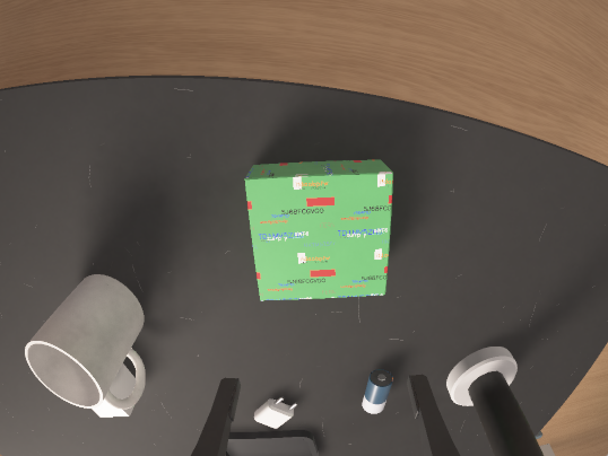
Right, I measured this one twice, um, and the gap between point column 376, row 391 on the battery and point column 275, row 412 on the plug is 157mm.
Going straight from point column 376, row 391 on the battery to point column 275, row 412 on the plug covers 157mm.
